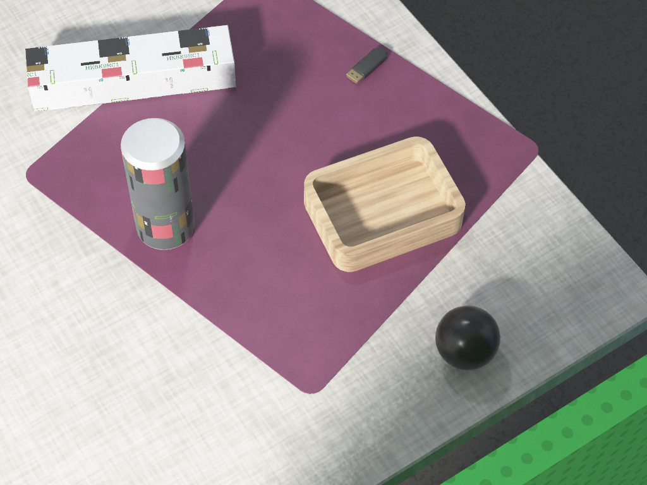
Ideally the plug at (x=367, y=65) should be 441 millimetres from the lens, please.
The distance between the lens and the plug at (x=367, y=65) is 1322 millimetres.
